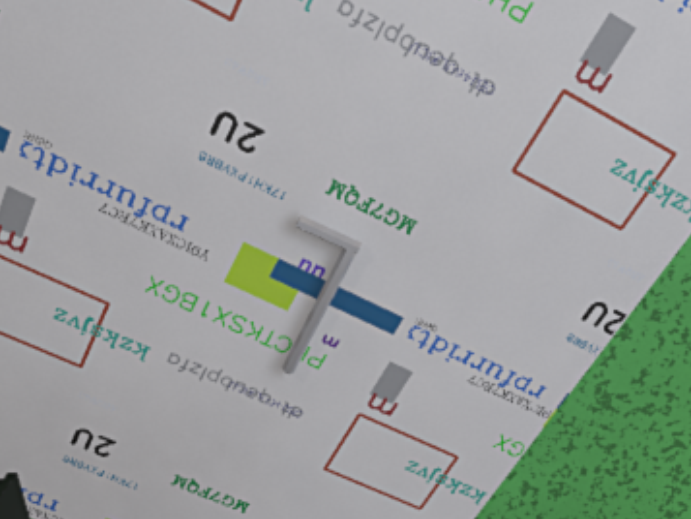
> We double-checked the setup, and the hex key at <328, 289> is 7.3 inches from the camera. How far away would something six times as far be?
43.8 inches.
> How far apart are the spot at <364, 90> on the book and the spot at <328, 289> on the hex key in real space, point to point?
Approximately 1.8 inches.
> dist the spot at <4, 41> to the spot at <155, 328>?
Approximately 2.7 inches.
